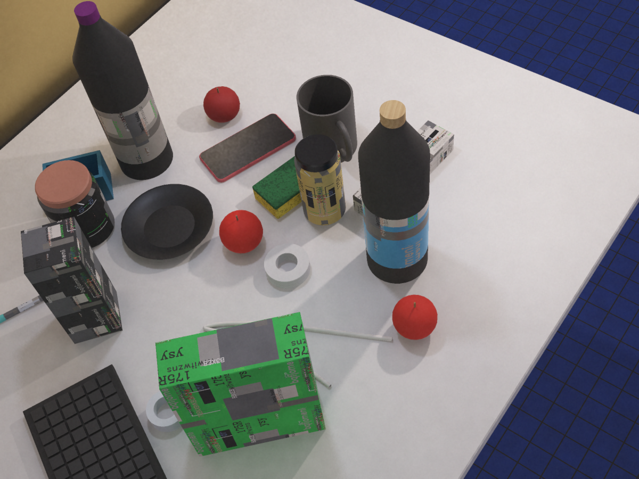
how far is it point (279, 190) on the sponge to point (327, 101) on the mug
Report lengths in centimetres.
It's about 17.1 cm.
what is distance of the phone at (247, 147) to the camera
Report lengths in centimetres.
Depth: 135.3 cm.
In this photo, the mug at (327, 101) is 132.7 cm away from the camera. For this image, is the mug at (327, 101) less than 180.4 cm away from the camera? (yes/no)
Yes
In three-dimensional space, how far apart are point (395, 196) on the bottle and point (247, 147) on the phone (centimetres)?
40 cm
